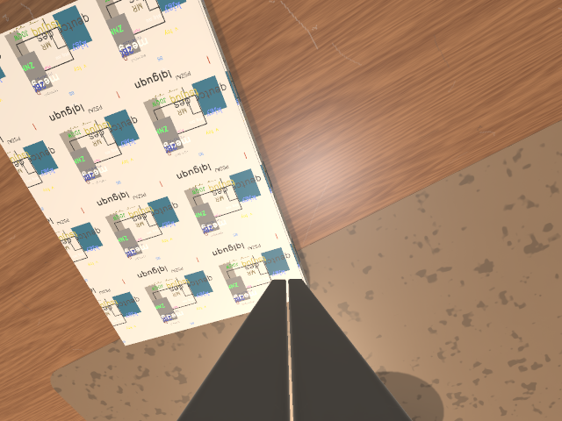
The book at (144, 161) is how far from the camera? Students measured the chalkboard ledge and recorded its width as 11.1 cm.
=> 22.5 cm.
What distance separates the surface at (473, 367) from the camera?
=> 28.9 cm.
